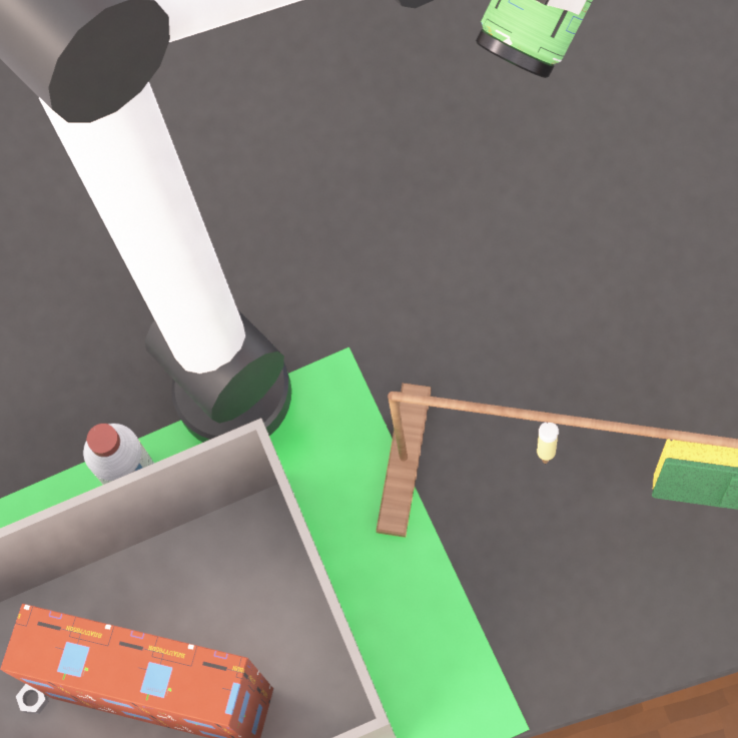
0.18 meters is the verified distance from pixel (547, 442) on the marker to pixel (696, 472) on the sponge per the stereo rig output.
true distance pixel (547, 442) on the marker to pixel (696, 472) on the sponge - 0.18 meters
